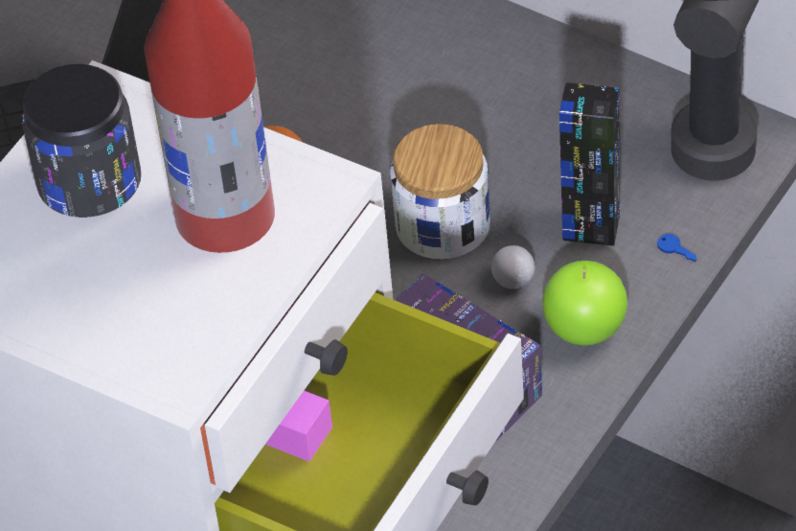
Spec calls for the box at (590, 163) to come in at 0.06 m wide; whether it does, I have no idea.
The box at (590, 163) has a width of 0.05 m.
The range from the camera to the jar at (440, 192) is 2.68 m.
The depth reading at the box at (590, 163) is 2.68 m.
